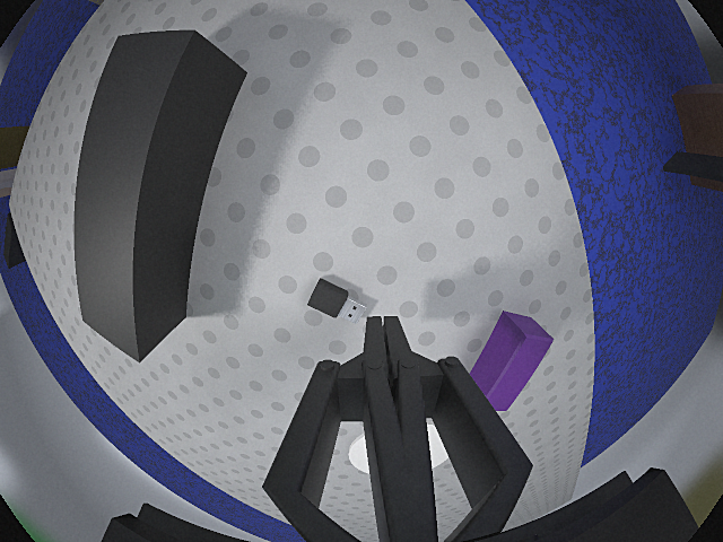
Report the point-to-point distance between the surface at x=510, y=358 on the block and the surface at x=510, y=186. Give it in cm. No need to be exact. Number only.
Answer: 10
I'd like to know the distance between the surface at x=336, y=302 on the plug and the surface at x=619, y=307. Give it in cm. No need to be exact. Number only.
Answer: 203
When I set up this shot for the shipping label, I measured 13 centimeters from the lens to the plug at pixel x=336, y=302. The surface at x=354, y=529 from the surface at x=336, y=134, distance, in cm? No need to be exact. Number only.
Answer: 51
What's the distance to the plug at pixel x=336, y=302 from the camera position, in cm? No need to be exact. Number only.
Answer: 13
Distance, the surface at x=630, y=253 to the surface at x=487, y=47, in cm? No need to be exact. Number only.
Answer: 175
